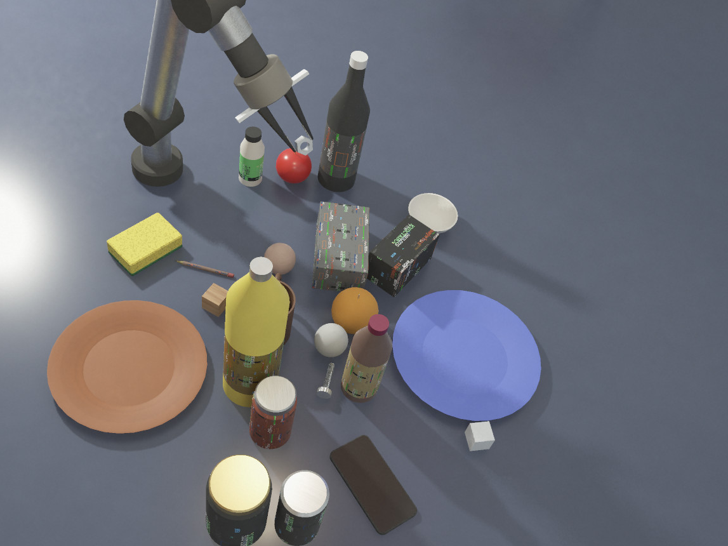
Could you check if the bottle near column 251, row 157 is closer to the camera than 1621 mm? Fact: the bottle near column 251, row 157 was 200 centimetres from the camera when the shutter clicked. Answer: No
